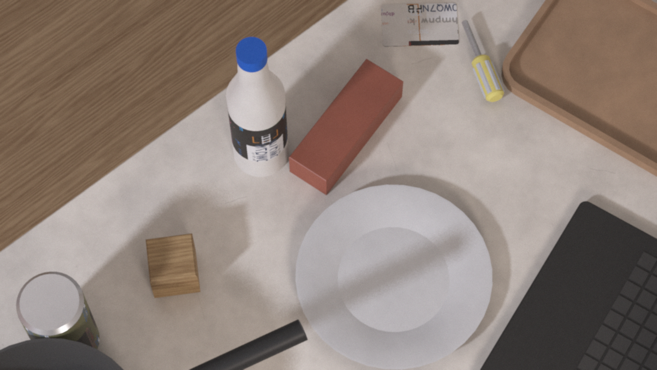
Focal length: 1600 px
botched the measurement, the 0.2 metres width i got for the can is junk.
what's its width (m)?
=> 0.07 metres.
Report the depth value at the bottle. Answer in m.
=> 1.6 metres.
